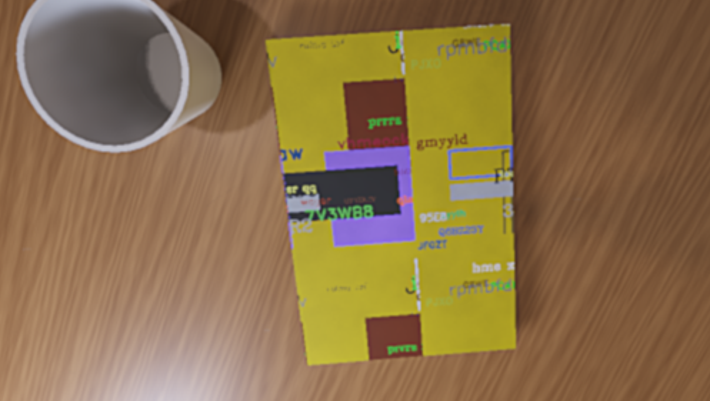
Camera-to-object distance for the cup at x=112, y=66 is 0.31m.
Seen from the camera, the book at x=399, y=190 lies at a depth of 0.325m.
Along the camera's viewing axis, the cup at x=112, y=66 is 0.31m out.
